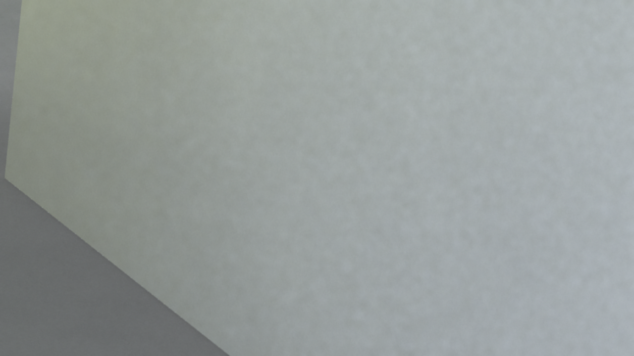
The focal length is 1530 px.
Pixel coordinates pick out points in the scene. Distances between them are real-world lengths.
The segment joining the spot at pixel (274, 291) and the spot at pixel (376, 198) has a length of 4.5cm.
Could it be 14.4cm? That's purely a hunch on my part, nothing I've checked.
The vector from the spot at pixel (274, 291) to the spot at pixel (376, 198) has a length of 4.5cm.
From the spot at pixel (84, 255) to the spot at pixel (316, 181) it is 10.6cm.
